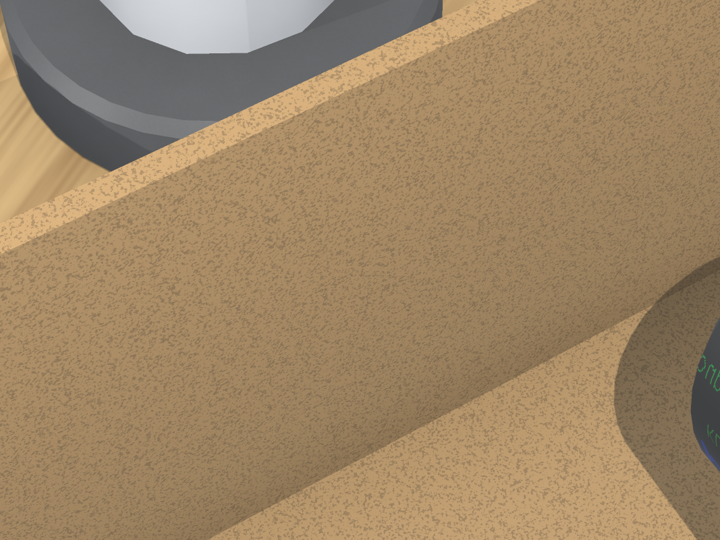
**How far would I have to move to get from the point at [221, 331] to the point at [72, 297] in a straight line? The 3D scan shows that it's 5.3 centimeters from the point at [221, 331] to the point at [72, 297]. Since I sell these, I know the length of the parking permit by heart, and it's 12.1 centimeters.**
5.3 centimeters

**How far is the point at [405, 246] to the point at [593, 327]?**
11 centimeters

